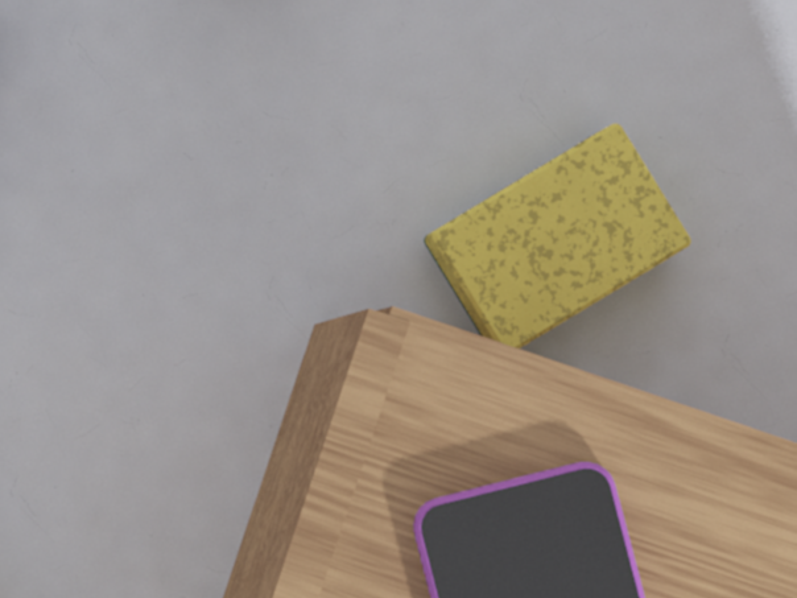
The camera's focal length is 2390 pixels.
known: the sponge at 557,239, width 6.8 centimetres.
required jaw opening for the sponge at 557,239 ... 6.8 centimetres
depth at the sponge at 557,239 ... 112.6 centimetres
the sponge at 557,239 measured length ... 10.7 centimetres
